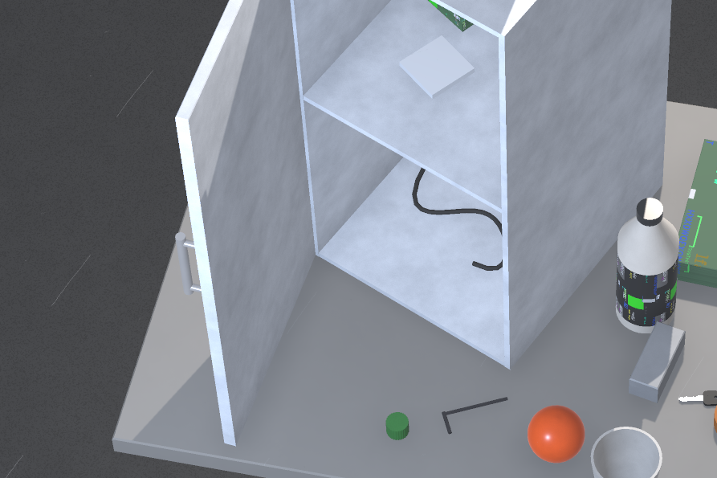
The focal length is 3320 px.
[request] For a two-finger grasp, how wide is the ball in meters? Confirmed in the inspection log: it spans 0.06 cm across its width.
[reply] That 0.06 cm doesn't fit this picture. I'd estimate 0.06 meters.
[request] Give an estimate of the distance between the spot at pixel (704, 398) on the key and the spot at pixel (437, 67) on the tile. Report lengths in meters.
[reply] 0.5 meters
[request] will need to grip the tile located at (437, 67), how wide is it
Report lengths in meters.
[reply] 0.06 meters
